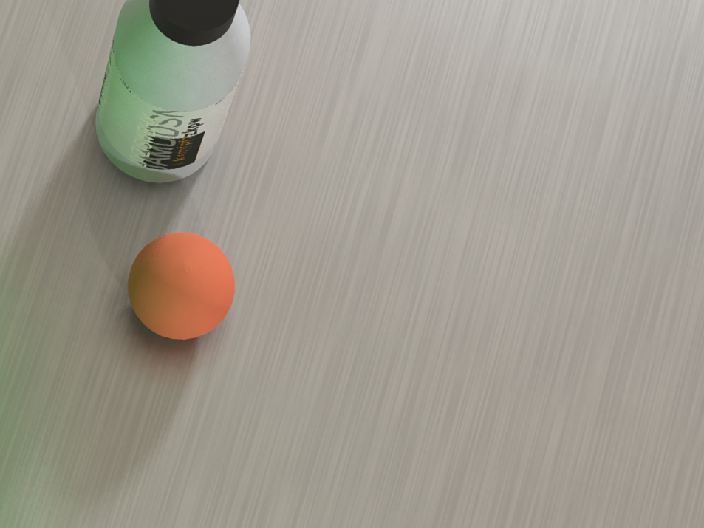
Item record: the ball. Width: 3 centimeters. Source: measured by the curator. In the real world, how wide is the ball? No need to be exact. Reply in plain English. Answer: The width across the ball works out to 3 centimeters.
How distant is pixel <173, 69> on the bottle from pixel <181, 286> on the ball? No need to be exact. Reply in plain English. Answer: The 3D distance between pixel <181, 286> on the ball and pixel <173, 69> on the bottle comes to 7 centimeters.
